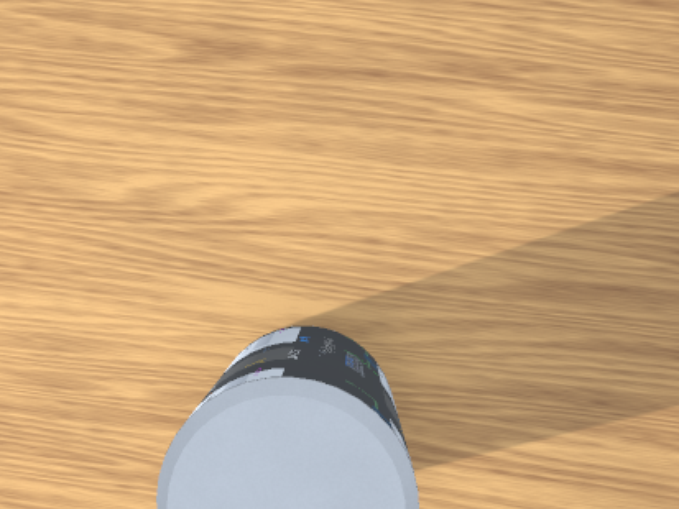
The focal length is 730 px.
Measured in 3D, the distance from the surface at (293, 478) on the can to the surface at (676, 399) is 18.5 centimetres.
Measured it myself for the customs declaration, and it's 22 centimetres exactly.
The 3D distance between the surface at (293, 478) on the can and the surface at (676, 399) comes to 22 centimetres.
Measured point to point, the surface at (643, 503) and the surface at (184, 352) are 23.9 centimetres apart.
